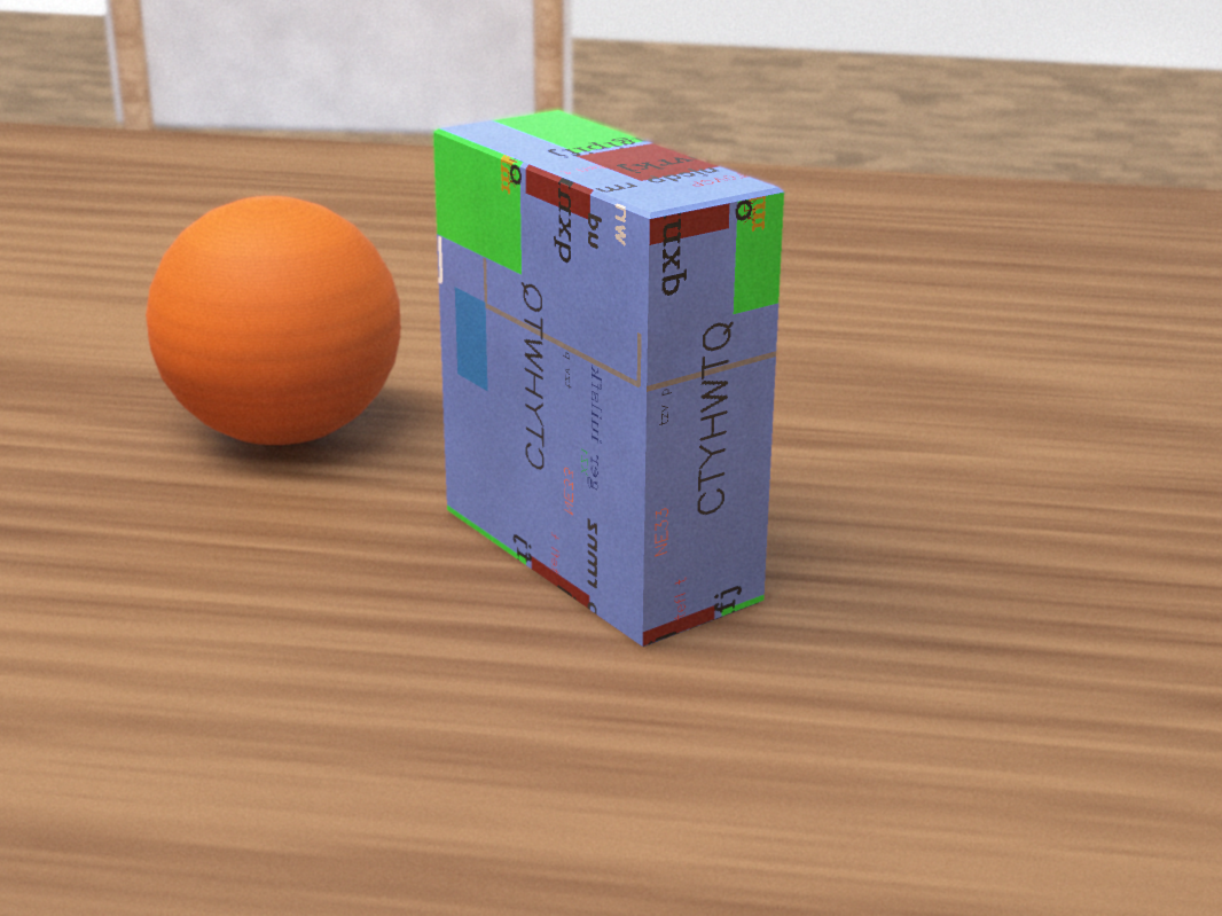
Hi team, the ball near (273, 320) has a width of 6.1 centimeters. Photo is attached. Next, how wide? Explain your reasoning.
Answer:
Physical size ≈ 6.1 cm (given)
Answer: 6.1 cm
